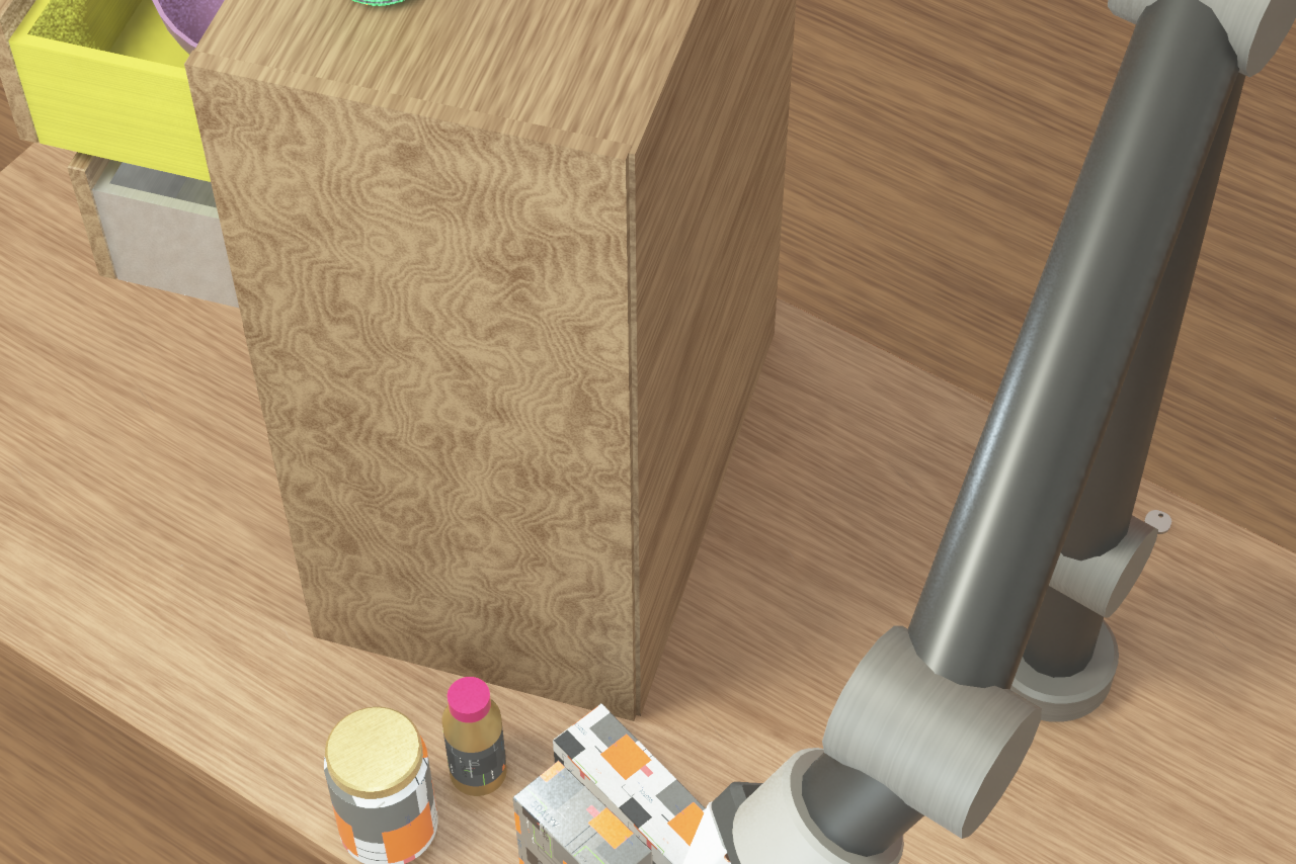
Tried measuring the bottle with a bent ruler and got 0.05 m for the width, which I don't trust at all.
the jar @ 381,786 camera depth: 1.53 m
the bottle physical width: 0.04 m
